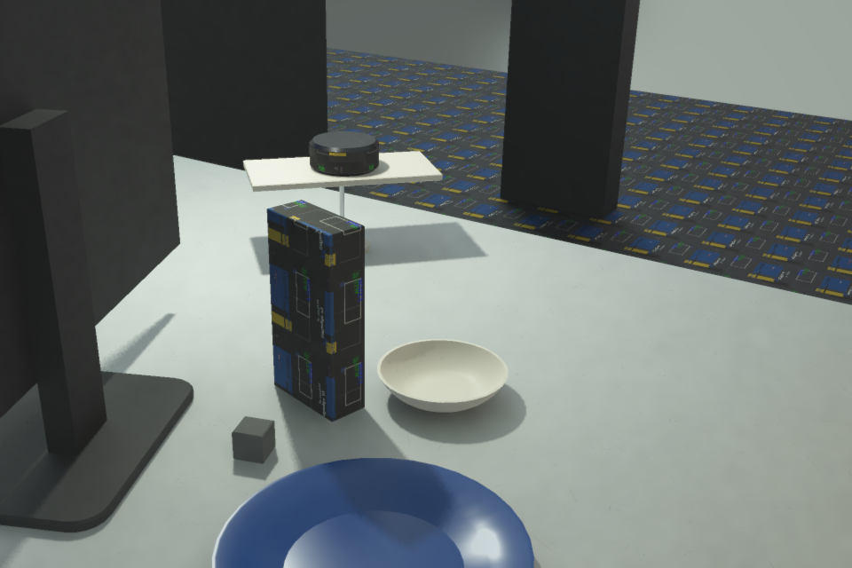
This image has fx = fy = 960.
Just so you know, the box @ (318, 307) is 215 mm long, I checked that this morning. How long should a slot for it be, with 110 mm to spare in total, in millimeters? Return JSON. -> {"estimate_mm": 325}
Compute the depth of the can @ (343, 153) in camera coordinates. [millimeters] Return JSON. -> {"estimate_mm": 1327}
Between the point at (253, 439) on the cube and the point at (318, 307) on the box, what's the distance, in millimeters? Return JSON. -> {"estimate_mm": 143}
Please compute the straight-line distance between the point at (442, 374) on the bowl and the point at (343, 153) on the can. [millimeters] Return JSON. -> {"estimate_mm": 394}
